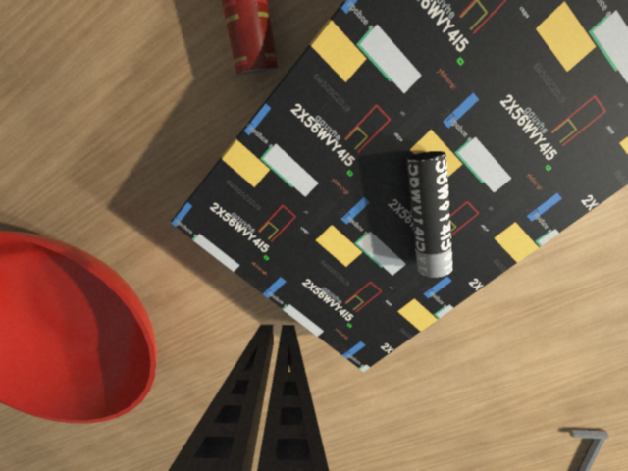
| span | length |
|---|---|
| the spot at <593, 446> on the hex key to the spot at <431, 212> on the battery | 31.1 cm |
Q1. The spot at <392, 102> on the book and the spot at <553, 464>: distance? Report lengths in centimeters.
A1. 37.7 cm

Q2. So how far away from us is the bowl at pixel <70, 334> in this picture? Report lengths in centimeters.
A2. 27.5 cm

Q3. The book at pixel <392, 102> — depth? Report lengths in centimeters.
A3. 15.6 cm

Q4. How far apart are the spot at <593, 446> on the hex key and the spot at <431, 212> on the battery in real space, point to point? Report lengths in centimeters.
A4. 31.1 cm

